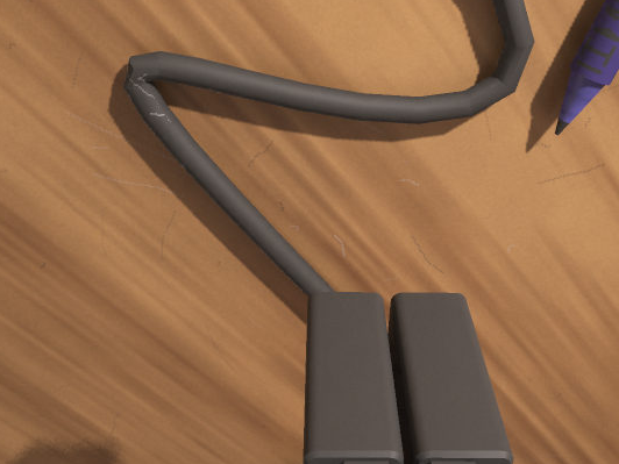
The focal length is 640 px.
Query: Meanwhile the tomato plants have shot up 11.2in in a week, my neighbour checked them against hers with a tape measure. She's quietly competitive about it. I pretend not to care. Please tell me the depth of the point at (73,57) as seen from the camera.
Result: About 5.5in
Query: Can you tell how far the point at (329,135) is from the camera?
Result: About 5.9in
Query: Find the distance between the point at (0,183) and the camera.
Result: About 6.1in
